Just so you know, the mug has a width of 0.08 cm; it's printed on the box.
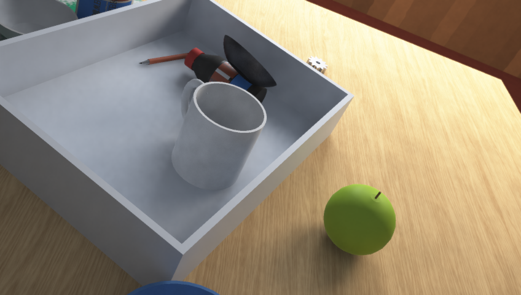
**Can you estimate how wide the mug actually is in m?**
0.08 cm can't be right. It looks like about 0.08 metres.

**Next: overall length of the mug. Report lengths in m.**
Somewhere around 0.124 metres.

